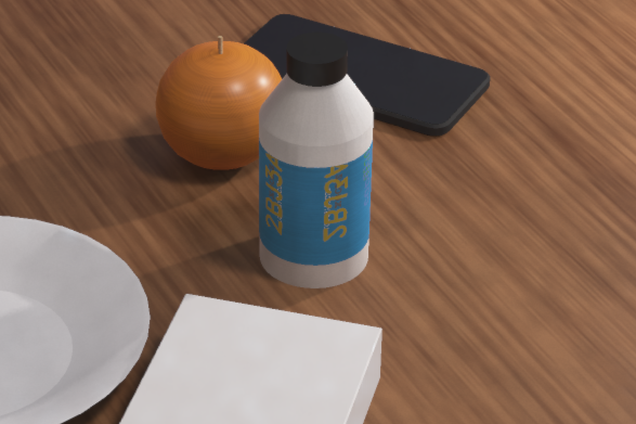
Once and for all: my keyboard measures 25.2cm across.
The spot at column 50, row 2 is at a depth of 128.7cm.
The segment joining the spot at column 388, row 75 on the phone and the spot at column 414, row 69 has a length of 1.7cm.
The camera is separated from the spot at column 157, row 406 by 92.5cm.
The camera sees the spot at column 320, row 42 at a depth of 100.4cm.
